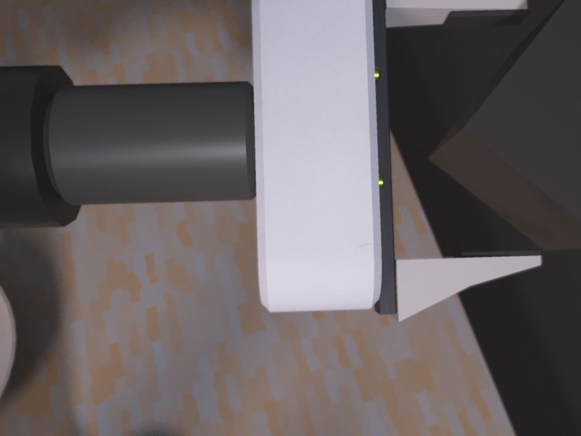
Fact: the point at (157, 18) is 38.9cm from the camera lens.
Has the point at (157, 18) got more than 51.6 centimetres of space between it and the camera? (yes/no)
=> No.
